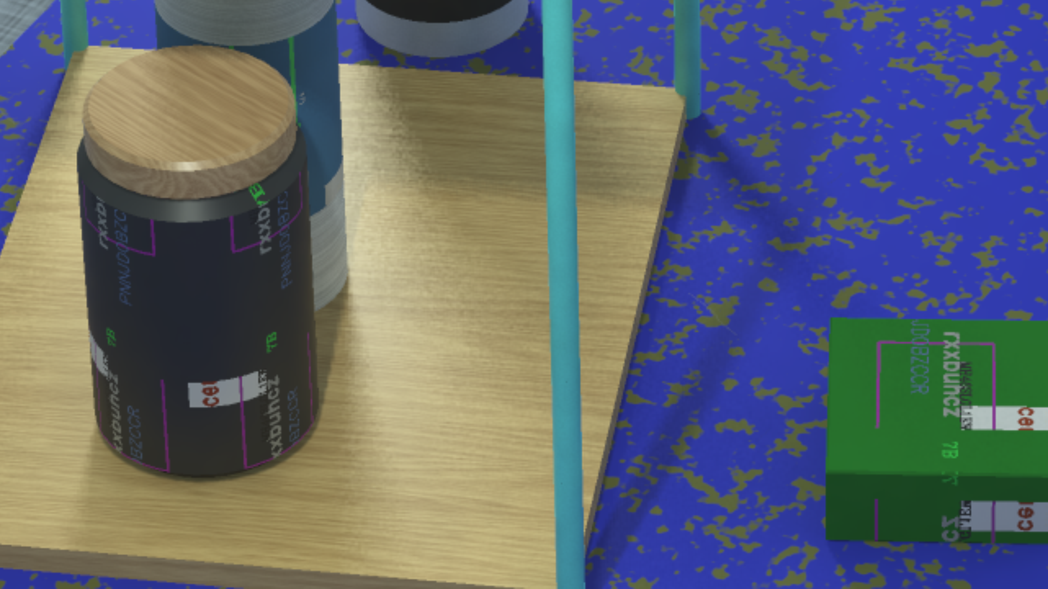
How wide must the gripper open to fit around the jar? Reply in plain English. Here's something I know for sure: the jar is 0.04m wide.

0.04m

